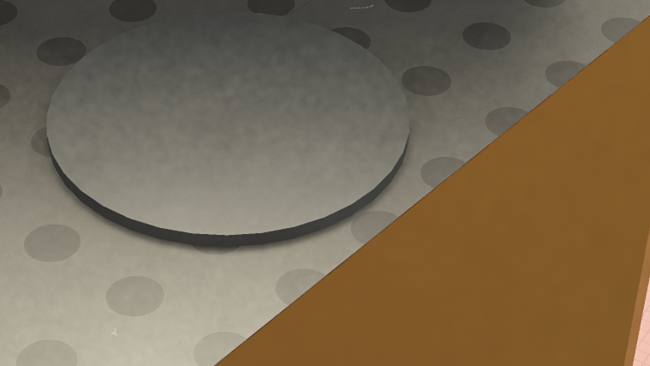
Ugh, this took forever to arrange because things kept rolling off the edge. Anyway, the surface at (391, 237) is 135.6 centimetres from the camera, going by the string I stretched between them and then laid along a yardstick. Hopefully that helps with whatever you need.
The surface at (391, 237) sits 135.6 centimetres from the camera.
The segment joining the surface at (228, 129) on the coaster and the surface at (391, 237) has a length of 84 centimetres.
